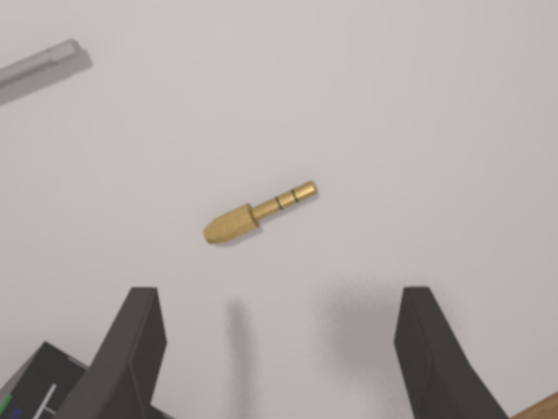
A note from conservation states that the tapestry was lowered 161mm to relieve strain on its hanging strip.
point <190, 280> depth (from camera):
214mm
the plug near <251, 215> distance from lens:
190mm
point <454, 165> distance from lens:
190mm
